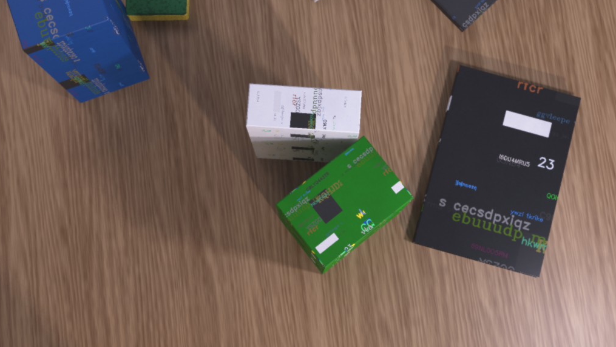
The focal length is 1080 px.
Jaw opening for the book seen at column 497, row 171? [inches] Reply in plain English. Something like 4.7 inches.
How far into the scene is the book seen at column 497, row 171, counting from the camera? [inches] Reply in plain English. Its depth is about 40.1 inches.
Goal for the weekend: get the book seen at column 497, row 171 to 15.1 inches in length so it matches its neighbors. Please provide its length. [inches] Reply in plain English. around 6.9 inches
